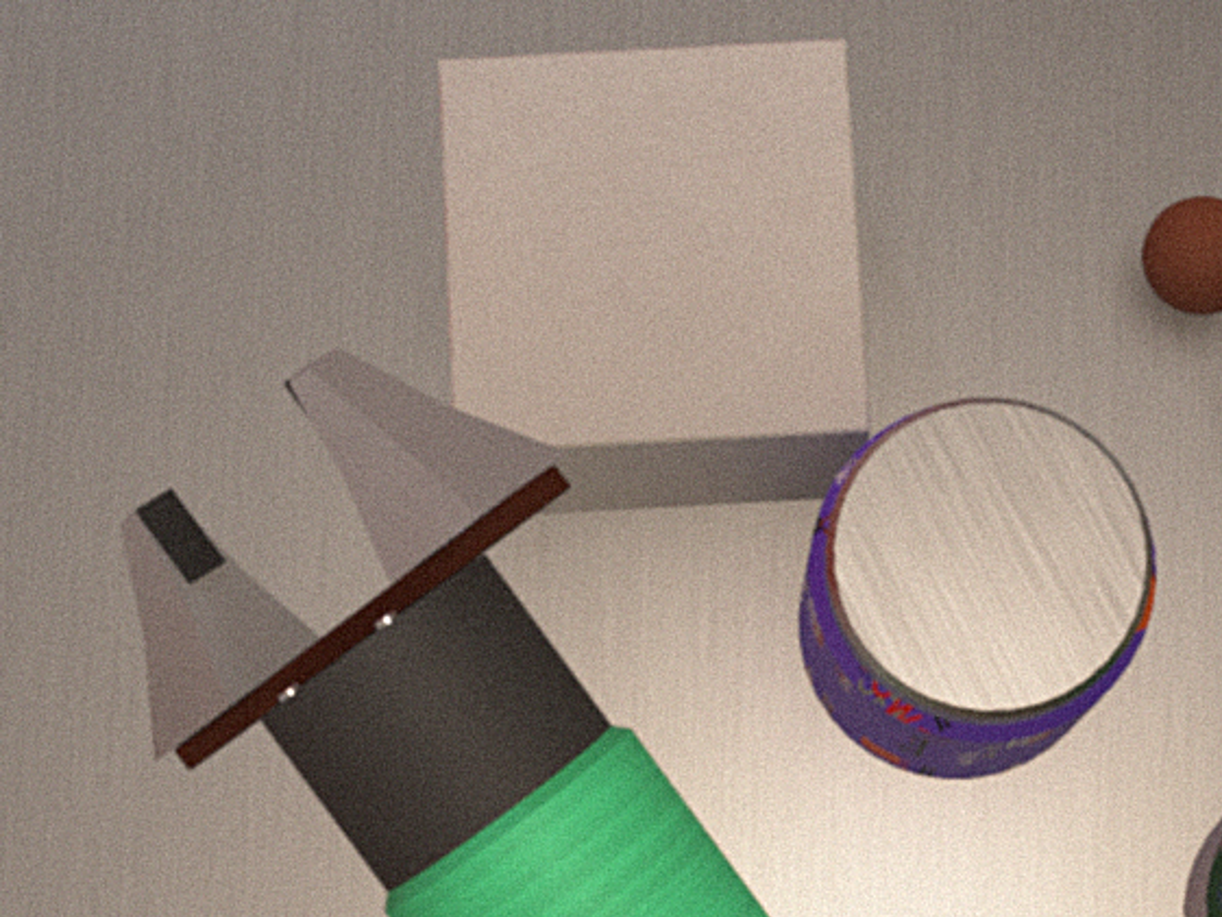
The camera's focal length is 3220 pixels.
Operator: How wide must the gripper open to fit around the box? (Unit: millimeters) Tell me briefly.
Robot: Around 102 mm, I'd say.
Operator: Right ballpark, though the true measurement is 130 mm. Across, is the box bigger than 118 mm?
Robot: yes
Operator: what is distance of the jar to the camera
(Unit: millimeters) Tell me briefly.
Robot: That's 964 mm.
